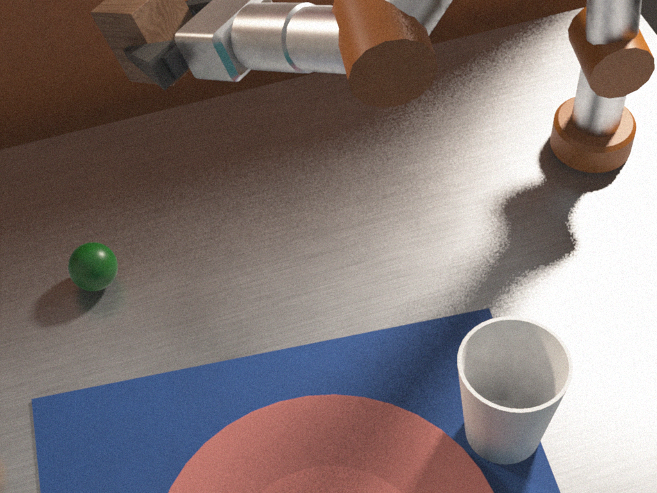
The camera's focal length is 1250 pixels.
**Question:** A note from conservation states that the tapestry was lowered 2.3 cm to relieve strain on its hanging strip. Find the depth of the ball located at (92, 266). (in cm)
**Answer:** about 107.3 cm

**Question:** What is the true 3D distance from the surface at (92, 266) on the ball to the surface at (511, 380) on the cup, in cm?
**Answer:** about 36.7 cm

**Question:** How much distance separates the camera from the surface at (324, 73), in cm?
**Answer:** about 127.5 cm

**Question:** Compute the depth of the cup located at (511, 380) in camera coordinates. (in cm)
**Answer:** about 100.1 cm

